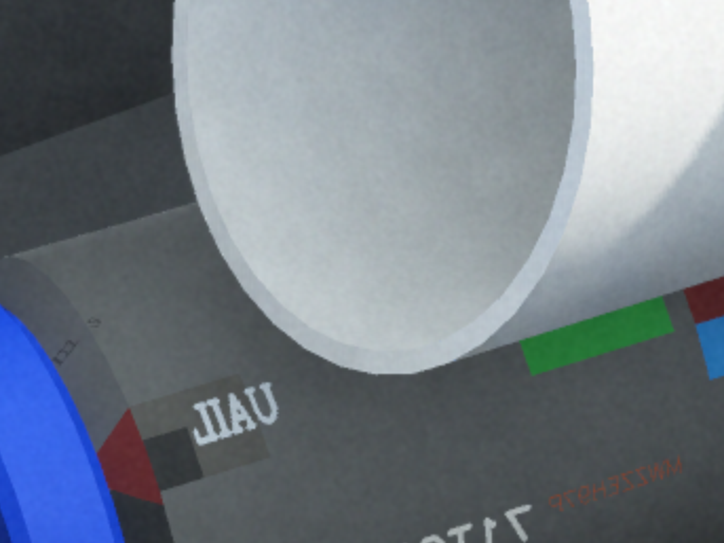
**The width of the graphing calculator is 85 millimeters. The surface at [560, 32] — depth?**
624 millimeters

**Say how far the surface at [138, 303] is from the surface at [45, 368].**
16 millimeters

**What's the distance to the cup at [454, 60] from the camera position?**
615 millimeters

